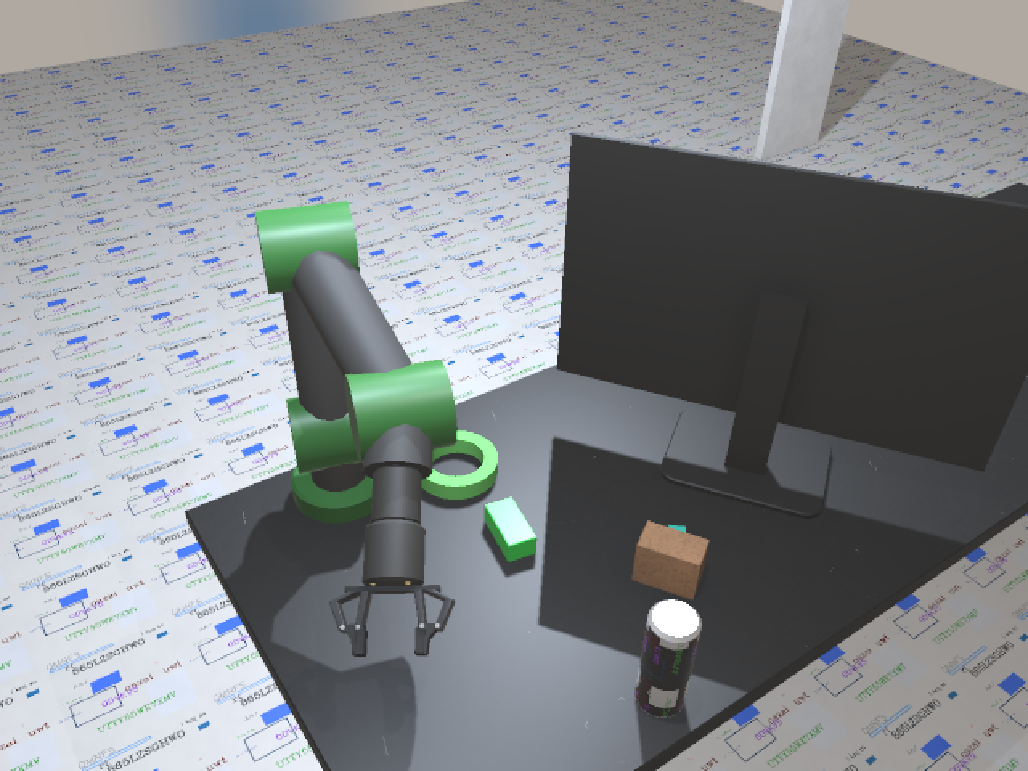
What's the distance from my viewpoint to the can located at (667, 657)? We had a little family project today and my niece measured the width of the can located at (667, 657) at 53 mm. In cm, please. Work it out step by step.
Actual size = 5.3 cm (given)
Endpoints: (641, 654), (693, 663)
Size in pixels = sqrt((693 - 641)^2 + (663 - 654)^2) = 53 px
Focal length ≈ 920 px
Distance from the camera = focal length * actual size / size in pixels = 920 * 5.3 / 53 = 92.0 cm
